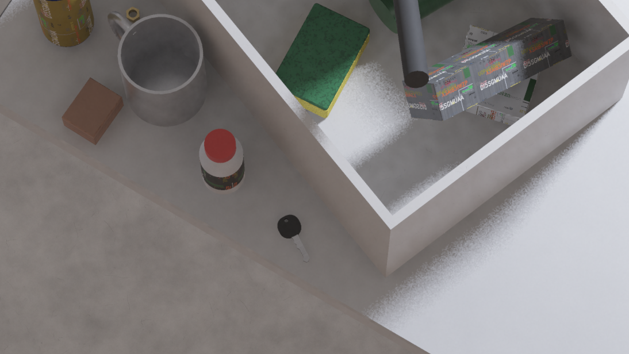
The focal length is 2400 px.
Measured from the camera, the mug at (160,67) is 7.8 feet away.
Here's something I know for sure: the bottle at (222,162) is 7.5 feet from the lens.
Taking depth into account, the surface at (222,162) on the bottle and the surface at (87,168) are 3 feet apart.
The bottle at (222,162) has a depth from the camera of 7.5 feet.
